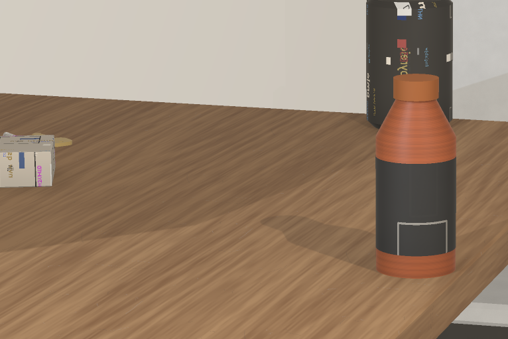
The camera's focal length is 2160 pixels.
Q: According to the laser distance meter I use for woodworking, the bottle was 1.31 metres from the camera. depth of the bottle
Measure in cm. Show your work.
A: Depth ≈ 131.0 cm (given)
There's nothing to calculate: the depth is 131.0 cm.
